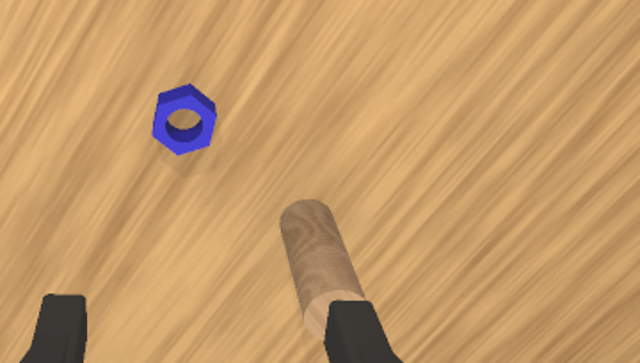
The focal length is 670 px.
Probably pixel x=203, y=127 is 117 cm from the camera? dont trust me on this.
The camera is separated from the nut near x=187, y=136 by 29.2 cm.
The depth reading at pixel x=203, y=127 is 28.5 cm.
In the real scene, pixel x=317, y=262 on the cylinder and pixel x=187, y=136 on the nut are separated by 7.7 cm, point to point.
